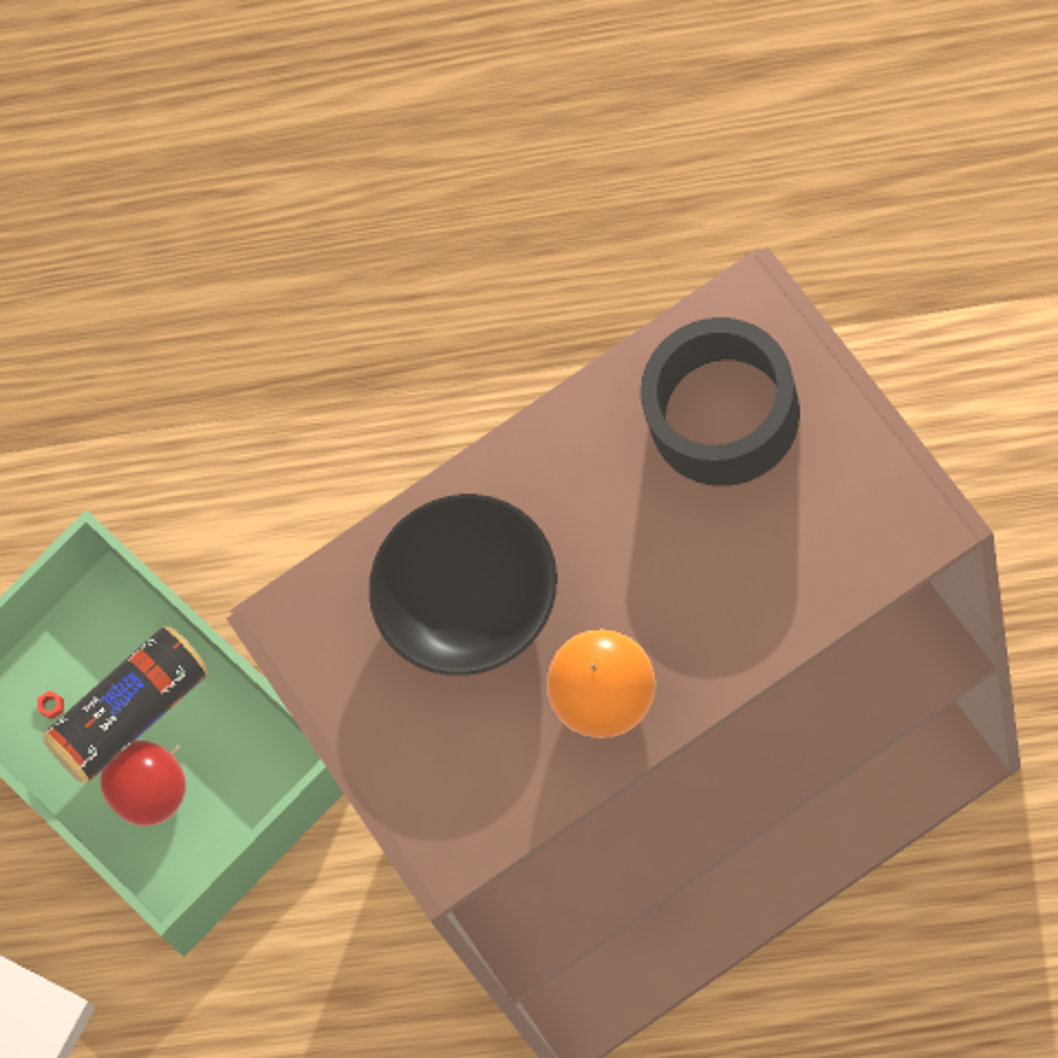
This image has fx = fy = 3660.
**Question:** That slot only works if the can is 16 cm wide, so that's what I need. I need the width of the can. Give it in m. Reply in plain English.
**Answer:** The can has a width of 0.05 metres.

